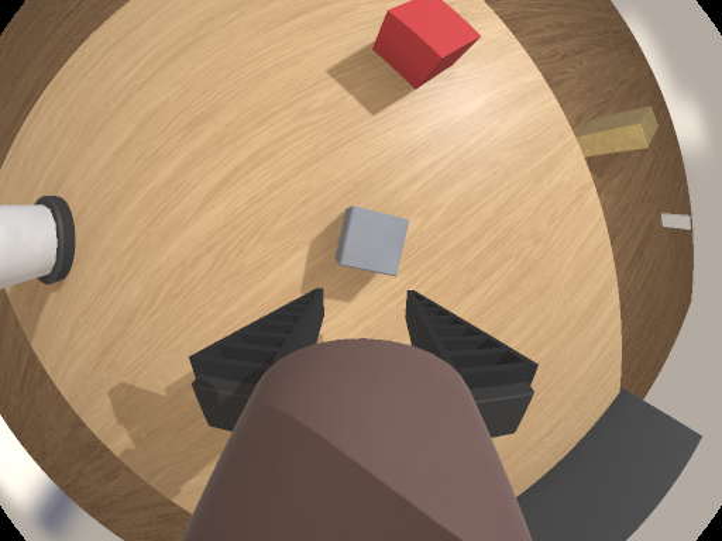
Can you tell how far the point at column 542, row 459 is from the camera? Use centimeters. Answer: ~31.7 cm
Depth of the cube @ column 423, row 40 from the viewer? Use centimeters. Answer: ~13 cm
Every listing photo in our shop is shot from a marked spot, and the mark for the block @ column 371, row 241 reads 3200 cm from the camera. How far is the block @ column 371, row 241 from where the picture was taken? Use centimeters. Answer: Roughly 16.4 cm. The 3200 cm figure must have the wrong number or unit.
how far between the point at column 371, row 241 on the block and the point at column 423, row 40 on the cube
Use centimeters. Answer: ~14.6 cm
